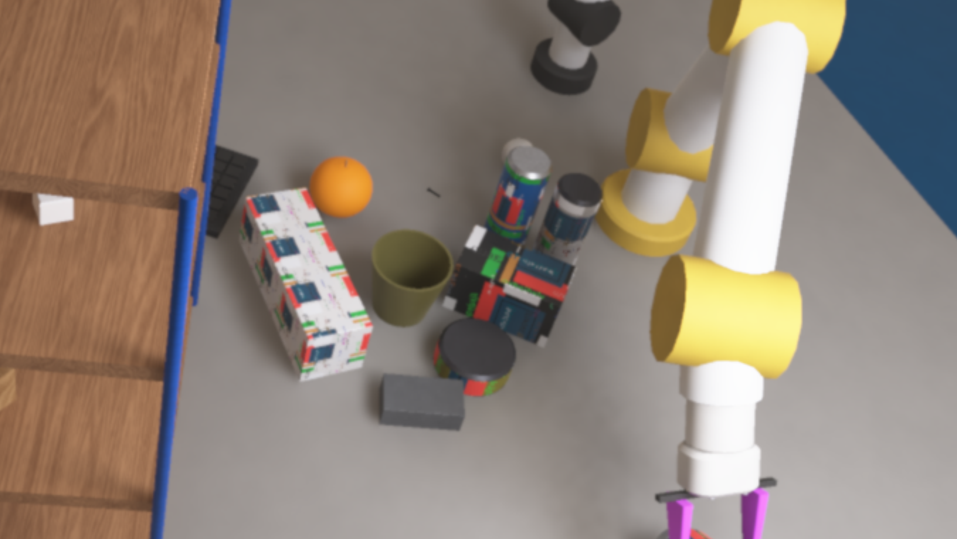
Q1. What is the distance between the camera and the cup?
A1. Roughly 141cm from the viewpoint.

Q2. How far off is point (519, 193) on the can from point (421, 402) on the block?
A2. They're about 27cm apart.

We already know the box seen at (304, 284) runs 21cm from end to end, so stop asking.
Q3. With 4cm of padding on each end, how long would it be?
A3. It works out to 29cm.

